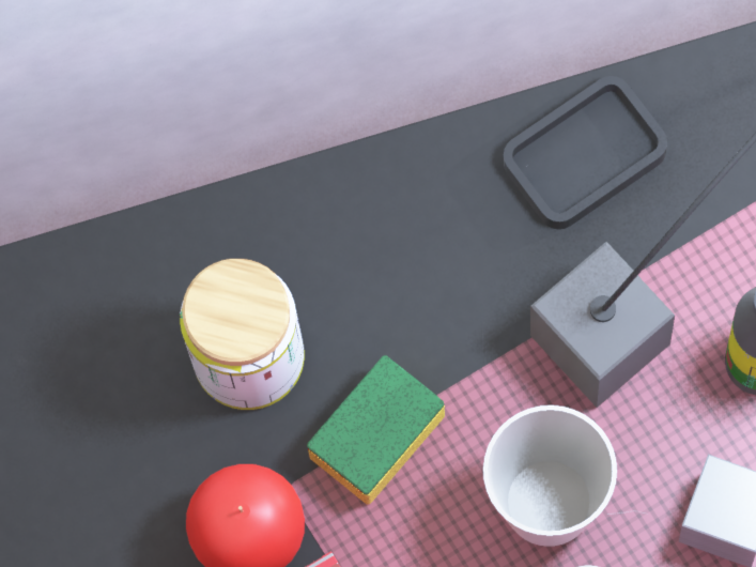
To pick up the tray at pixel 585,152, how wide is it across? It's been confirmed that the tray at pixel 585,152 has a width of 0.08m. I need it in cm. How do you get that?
Physical size ~ 8.0 cm, as given
No estimate is needed, so the answer is 8.0 cm.
